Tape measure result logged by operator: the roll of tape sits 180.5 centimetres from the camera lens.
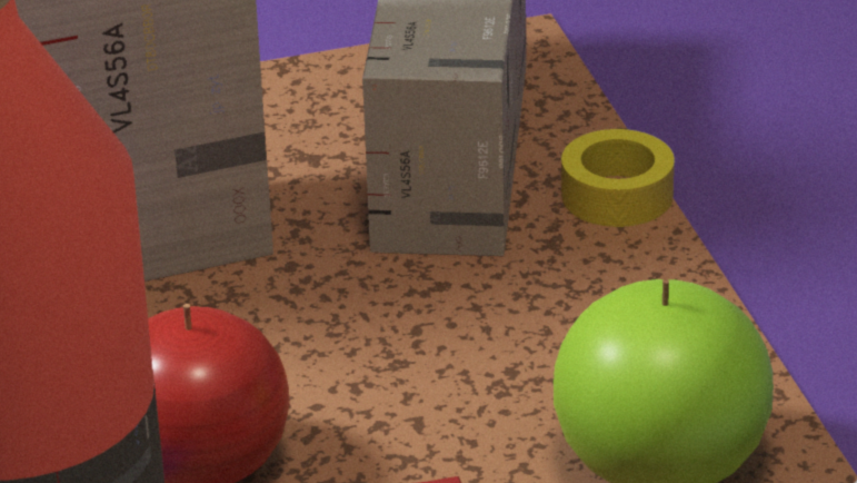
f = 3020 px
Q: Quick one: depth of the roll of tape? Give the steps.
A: Depth ≈ 180.5 cm (given)
Answer: 180.5 cm
